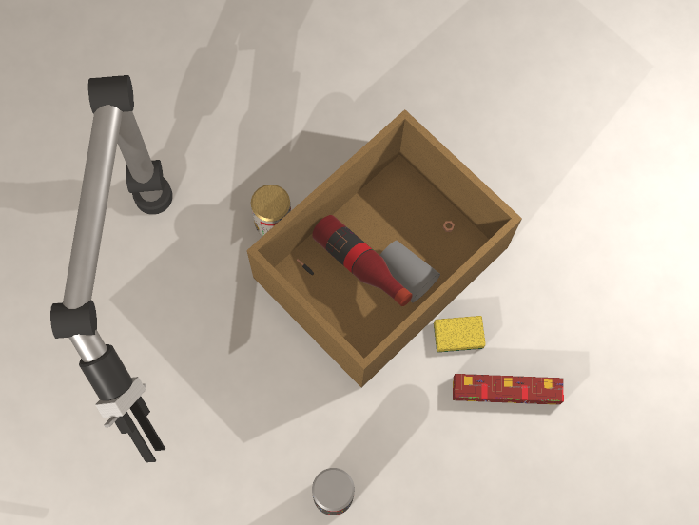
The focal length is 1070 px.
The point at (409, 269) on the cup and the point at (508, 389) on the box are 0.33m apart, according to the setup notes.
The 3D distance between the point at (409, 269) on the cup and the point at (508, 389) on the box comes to 0.33m.
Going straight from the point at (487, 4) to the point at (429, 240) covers 0.62m.
